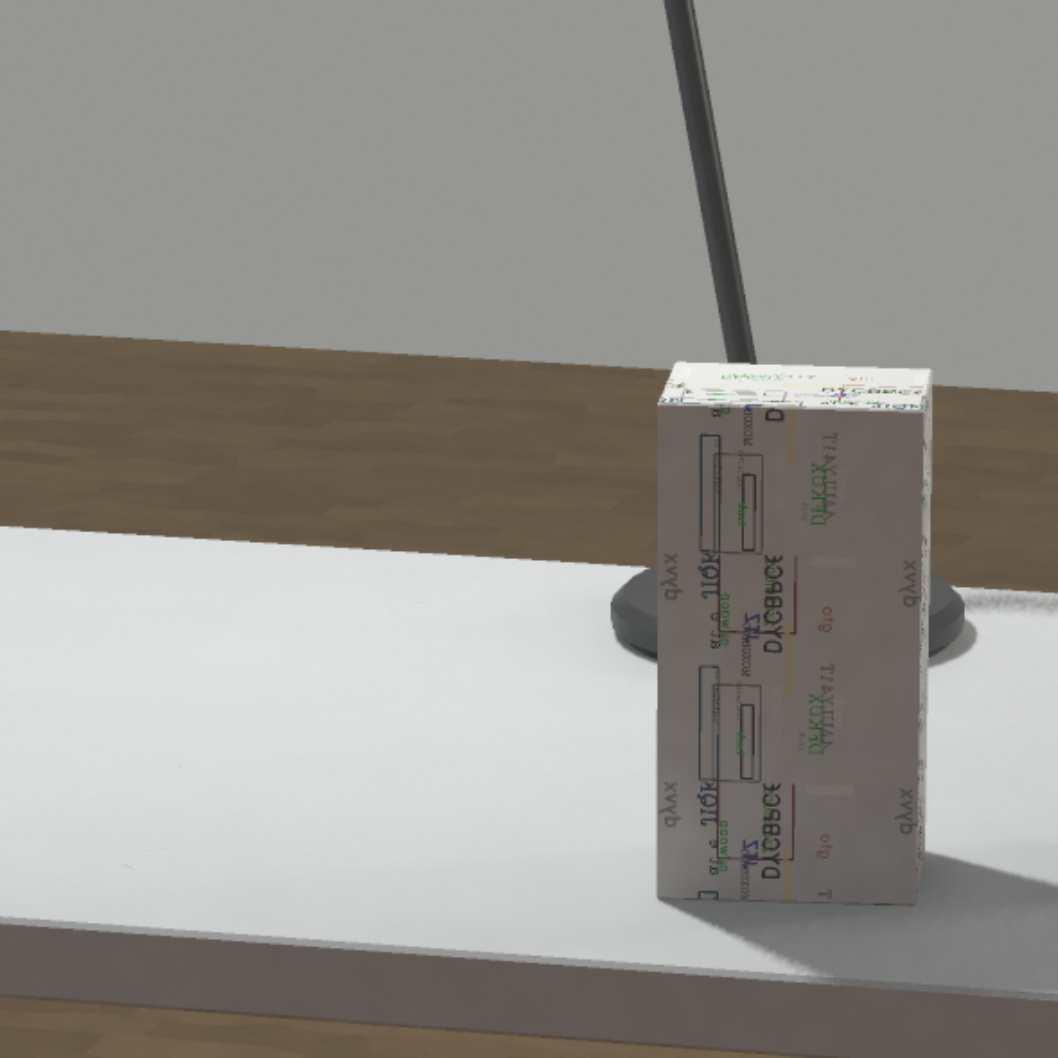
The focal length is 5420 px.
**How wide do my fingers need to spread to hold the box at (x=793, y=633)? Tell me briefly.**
Probably around 0.09 m.

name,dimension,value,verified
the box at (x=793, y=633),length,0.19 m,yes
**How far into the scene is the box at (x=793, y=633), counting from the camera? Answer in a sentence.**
The camera is 1.9 m from the box at (x=793, y=633).

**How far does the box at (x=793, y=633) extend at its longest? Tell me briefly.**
0.19 m.

